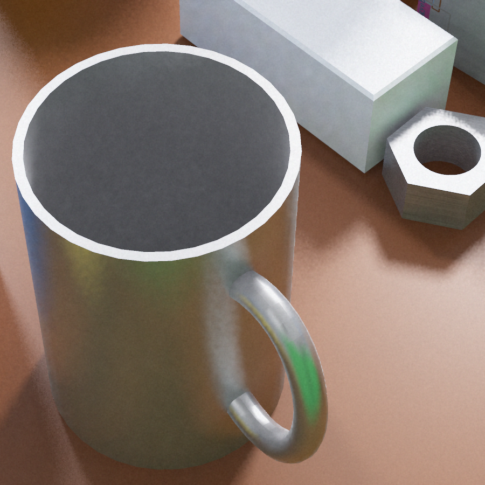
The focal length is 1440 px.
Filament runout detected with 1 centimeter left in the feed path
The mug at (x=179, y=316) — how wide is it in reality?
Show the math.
Distance ≈ 42.2 cm
Edge pixels: (31, 273), (294, 246)
Apparent span = √((294 - 31)² + (273 - 246)²) = 264 px
True span = distance × apparent span / focal length = 42.2 × 264 / 1440 = 7.7 cm
